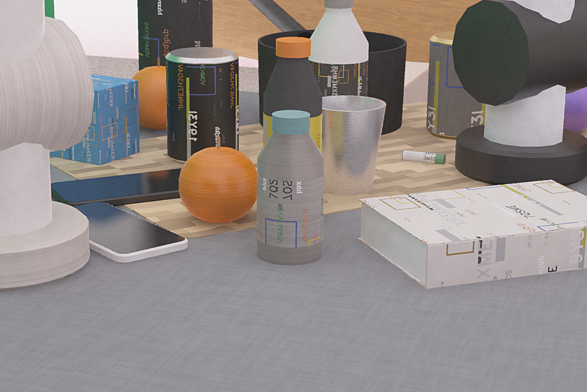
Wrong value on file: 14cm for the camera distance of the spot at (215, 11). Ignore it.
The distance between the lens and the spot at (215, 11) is 663.6cm.
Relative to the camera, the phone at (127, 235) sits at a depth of 106.6cm.
